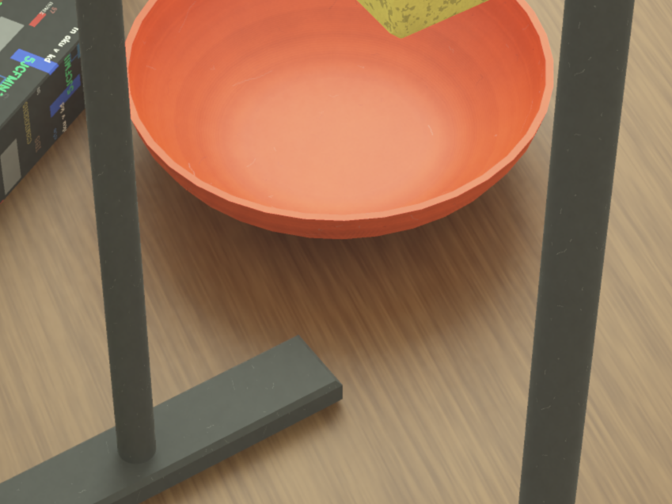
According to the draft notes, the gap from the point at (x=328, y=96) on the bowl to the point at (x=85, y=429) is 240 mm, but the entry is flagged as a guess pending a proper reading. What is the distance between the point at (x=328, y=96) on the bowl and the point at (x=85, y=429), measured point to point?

198 mm

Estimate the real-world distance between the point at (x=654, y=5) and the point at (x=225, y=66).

192 mm

